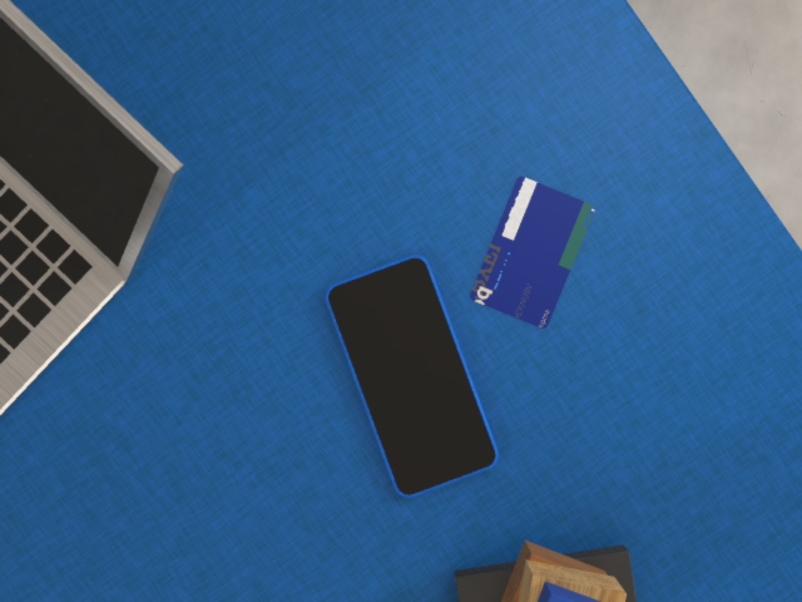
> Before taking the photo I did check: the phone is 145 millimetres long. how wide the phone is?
69 millimetres
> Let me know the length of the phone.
145 millimetres
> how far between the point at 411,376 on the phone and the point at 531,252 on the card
112 millimetres
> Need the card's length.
86 millimetres
